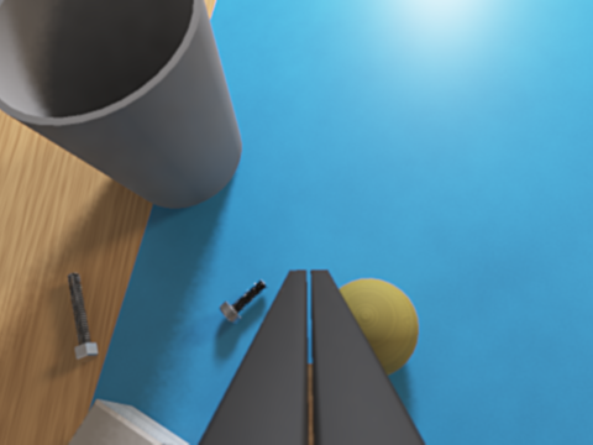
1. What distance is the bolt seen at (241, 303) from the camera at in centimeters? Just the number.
26
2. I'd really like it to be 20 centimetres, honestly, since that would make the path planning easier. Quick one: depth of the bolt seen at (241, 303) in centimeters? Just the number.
26
